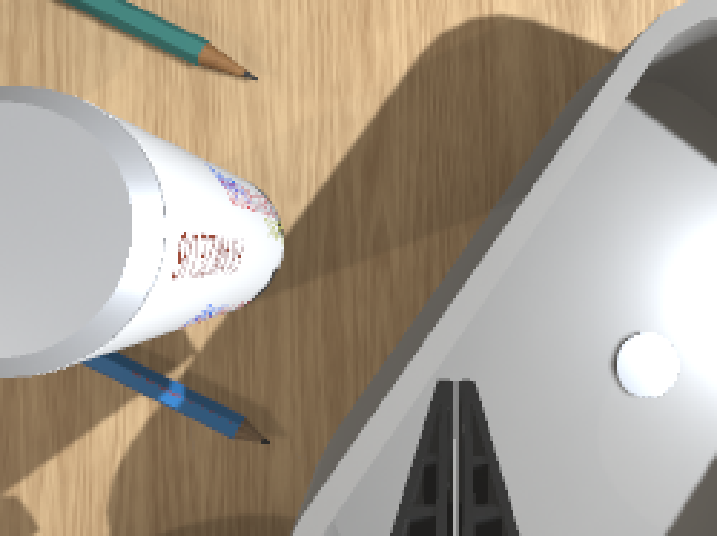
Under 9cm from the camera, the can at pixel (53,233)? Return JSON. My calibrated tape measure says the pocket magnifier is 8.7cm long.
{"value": false}

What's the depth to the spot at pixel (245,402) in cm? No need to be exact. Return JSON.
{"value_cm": 26}

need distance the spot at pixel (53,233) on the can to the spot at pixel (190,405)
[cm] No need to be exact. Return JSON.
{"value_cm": 14}

